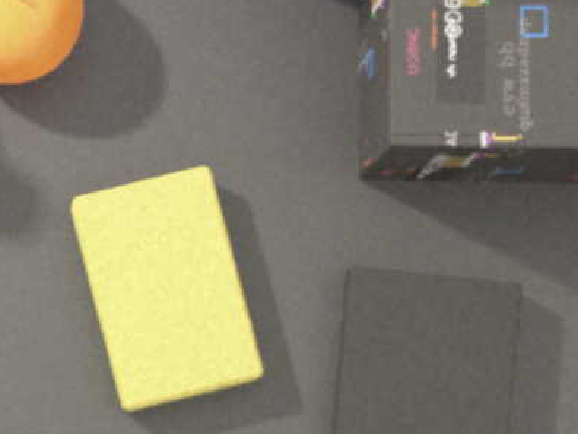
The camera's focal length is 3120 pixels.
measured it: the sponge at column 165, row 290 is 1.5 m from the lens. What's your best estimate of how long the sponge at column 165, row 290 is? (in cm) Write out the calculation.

Distance = 150.0 cm, as given
Opposite edges: (138, 183), (193, 395)
Size in pixels = sqrt((193 - 138)^2 + (395 - 183)^2) = 219 px
True size = distance * size in pixels / focal length = 150.0 * 219 / 3120 = 10.5 cm
